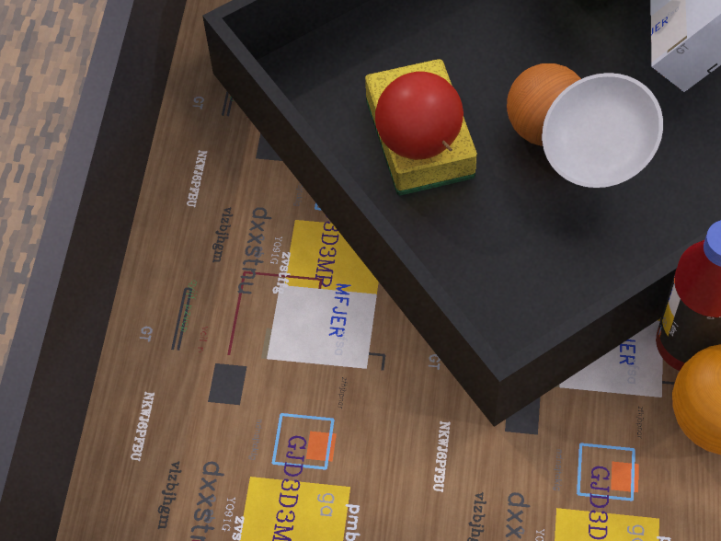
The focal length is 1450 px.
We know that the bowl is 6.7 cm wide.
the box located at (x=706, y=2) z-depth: 82.4 cm
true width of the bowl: 6.7 cm
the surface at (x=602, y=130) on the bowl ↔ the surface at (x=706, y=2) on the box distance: 9.4 cm
